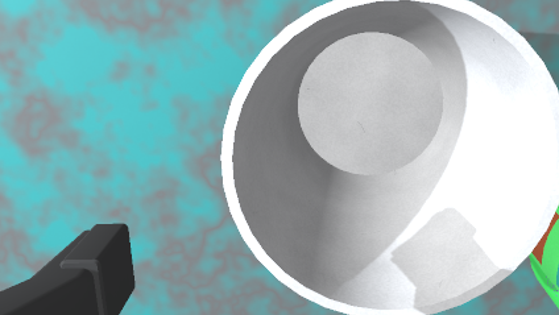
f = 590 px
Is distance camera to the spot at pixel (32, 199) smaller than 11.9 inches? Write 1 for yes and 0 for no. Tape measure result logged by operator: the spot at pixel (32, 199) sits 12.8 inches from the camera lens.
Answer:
0.
